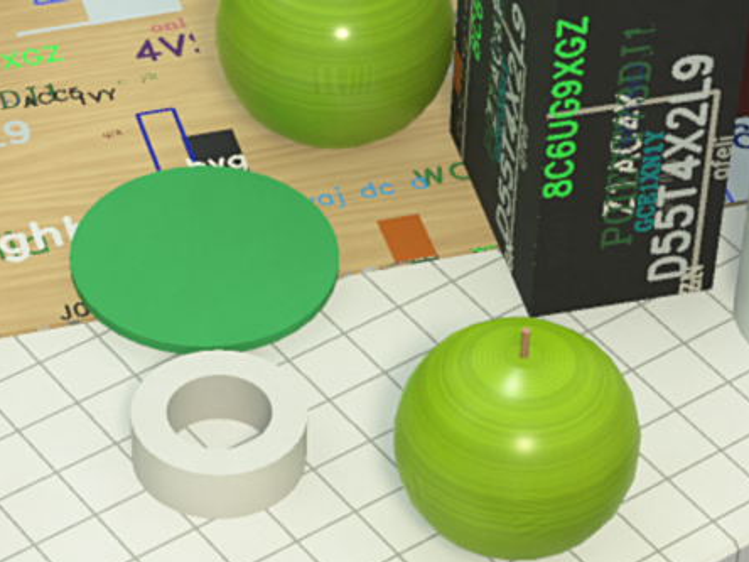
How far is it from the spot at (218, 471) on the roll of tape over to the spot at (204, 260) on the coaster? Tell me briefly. I'd say 4.2 in.
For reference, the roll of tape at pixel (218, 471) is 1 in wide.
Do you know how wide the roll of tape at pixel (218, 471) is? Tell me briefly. Using the given value, 1 in.
